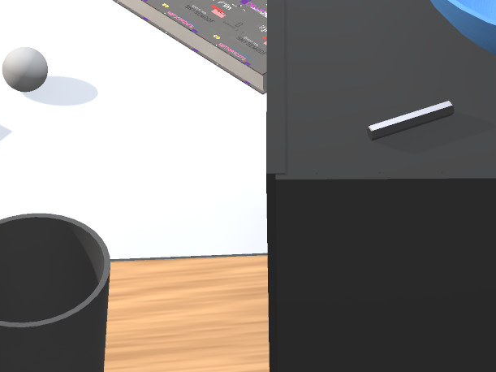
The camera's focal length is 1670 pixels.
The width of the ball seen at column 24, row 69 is 1.1 inches.
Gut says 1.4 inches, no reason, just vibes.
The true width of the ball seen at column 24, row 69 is 1.1 inches.
